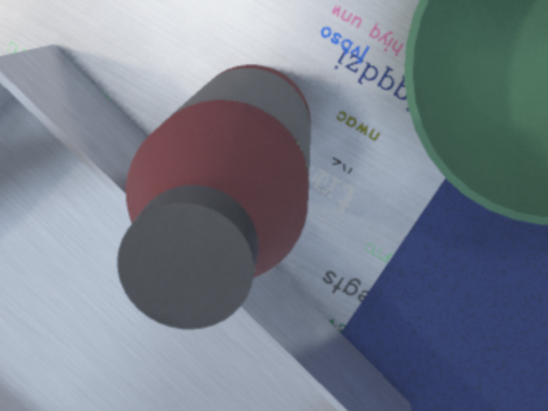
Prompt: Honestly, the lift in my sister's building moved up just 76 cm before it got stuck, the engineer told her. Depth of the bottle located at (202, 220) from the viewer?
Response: 14 cm, roughly.

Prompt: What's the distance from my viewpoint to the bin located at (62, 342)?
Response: About 33 cm from the camera.

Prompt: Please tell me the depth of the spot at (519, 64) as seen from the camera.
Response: Somewhere near 27 cm.

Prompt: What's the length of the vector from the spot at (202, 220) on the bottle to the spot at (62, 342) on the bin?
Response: Roughly 22 cm in a straight line.

